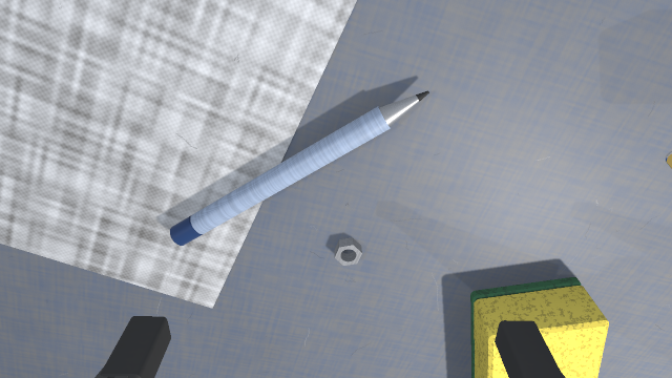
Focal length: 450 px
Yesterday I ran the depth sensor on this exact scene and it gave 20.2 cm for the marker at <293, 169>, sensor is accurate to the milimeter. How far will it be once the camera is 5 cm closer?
That comes to 15.2 cm.

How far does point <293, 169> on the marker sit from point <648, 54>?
16.1 cm

